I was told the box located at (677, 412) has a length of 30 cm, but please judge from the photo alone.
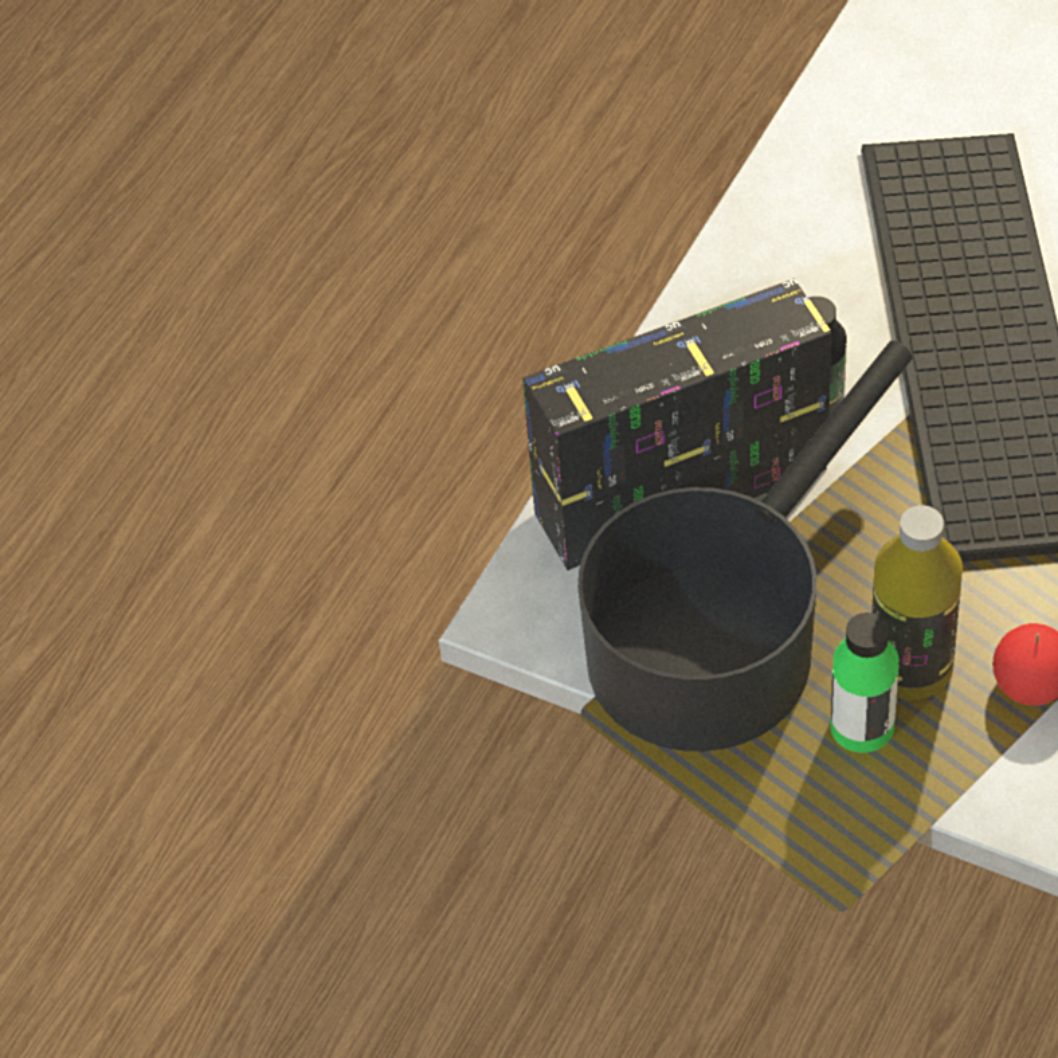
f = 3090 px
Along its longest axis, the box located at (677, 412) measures 23 cm.
